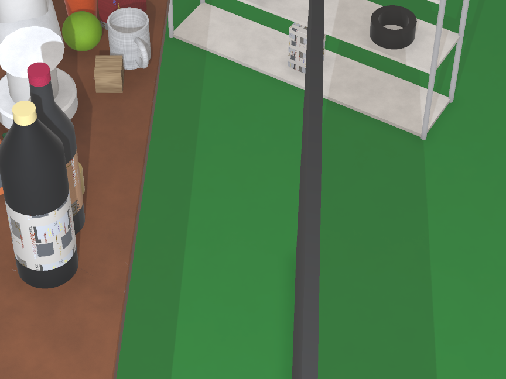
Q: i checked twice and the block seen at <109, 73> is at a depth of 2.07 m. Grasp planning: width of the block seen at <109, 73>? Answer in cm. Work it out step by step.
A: Distance from the camera ≈ 207.0 cm (as stated)
Opposite edges: (94, 73), (123, 73)
Span in the image = 123 − 94 = 29 px
Focal length ≈ 1350 px
Real span = distance from the camera × span in the image / focal length = 207.0 × 29 / 1350 = 4.4 cm
